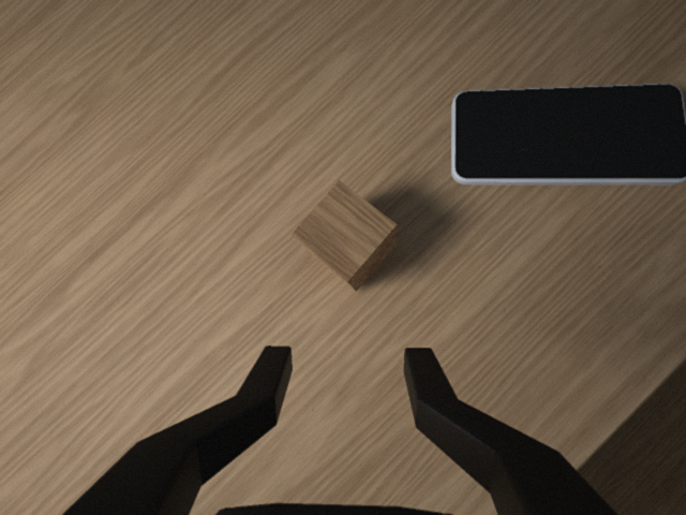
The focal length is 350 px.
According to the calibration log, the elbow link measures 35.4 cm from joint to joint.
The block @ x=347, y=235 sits 22.4 cm from the camera.
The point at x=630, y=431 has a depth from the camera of 84.7 cm.
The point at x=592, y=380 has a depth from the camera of 23.2 cm.
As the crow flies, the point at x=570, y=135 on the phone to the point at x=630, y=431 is 93.3 cm.
